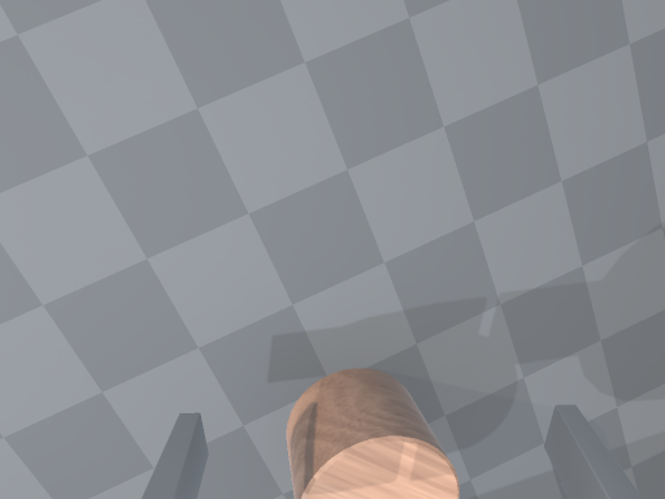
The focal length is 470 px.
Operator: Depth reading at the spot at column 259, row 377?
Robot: Roughly 13.5 cm
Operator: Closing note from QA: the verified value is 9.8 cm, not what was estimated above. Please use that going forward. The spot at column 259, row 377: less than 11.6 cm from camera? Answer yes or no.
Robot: Yes
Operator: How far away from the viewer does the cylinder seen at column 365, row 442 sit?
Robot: Roughly 7.9 cm
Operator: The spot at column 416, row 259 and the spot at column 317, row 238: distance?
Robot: Roughly 2.1 cm
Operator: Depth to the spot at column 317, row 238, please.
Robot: Roughly 9.2 cm
